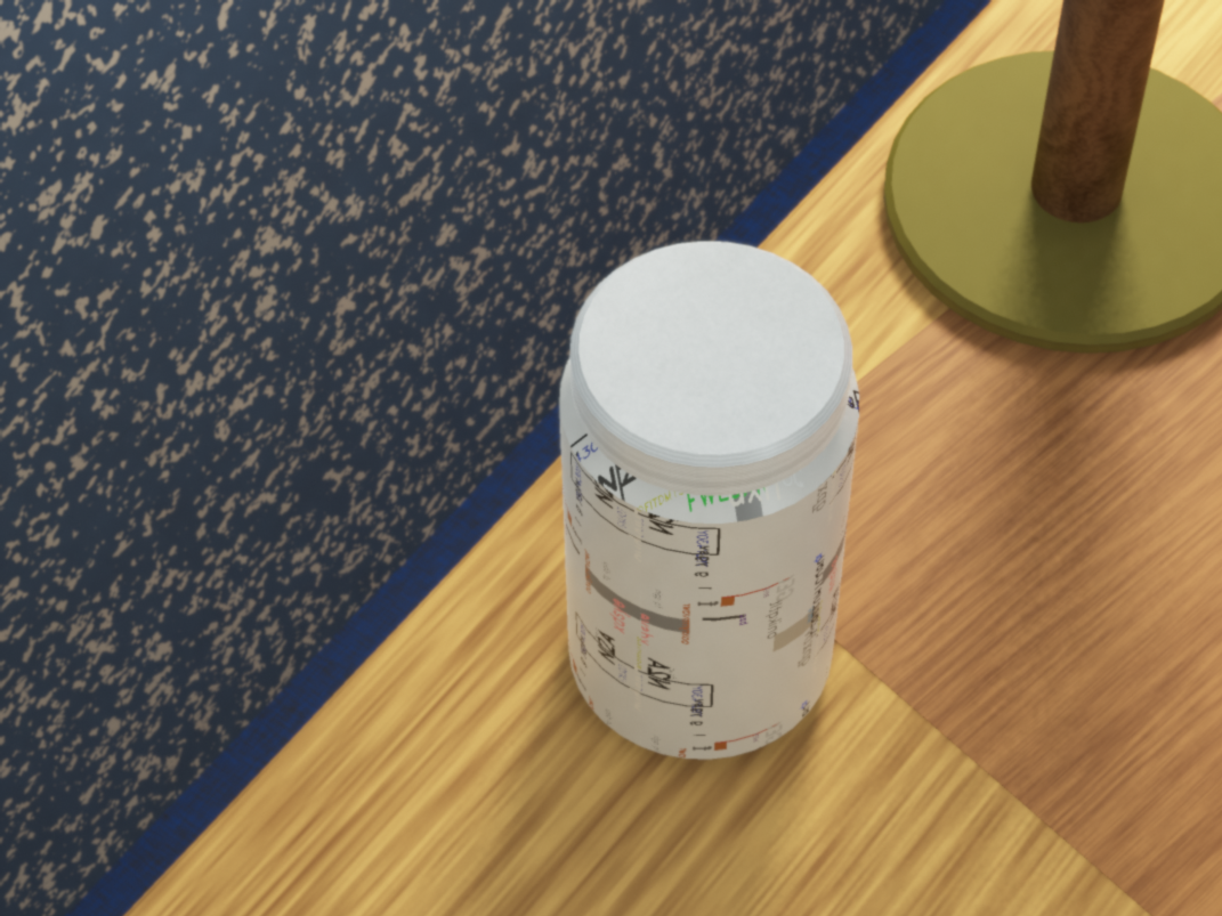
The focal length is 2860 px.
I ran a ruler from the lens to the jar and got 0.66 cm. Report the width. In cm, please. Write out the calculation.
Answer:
0.66 cm can't be right, so I'll go by the picture.
Distance from the camera ≈ 66.1 cm
Edge pixels: (563, 500), (849, 500)
Size in the image = 849 − 563 = 286 px
True size = distance from the camera × size in the image / focal length = 66.1 × 286 / 2860 = 6.6 cm
